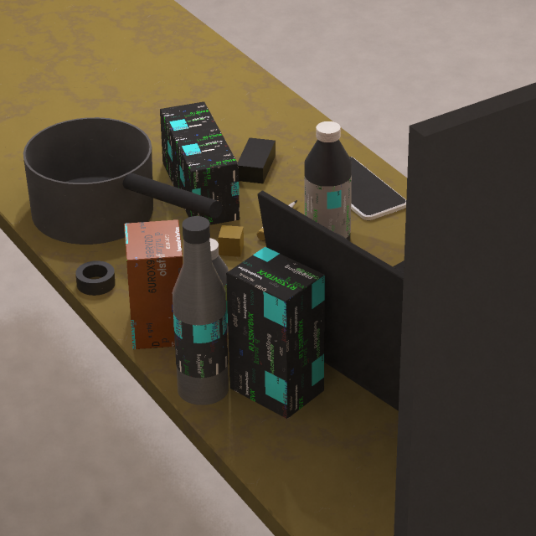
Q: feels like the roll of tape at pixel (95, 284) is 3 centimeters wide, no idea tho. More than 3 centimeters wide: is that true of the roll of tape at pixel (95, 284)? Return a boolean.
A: true
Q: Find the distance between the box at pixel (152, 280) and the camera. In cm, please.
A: about 207 centimeters
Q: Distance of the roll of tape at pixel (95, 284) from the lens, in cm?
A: about 221 centimeters
